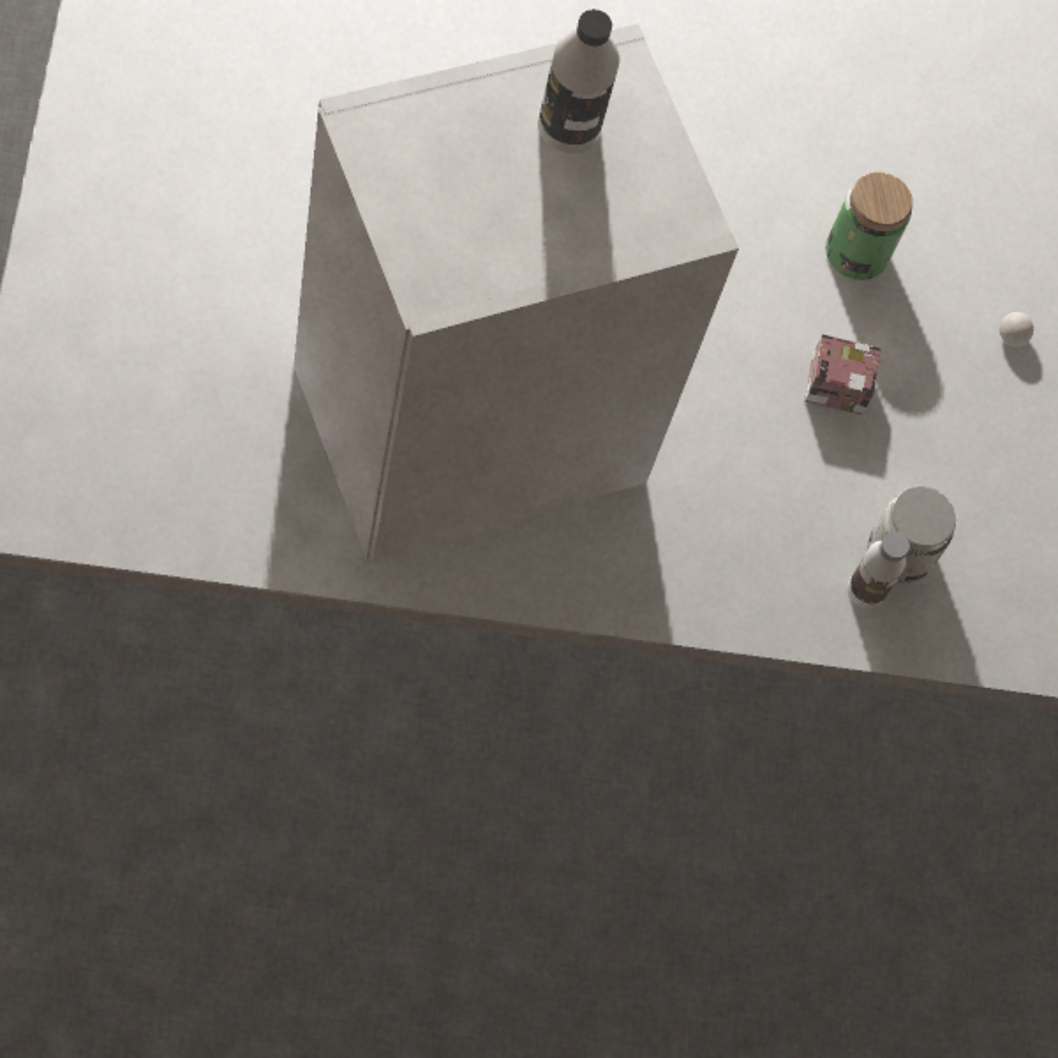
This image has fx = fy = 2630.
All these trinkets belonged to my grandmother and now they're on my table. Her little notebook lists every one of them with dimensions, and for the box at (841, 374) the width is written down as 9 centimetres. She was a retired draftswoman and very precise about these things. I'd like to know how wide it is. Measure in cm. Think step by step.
Real size = 9.0 cm (given)
No estimate is needed, so the answer is 9.0 cm.
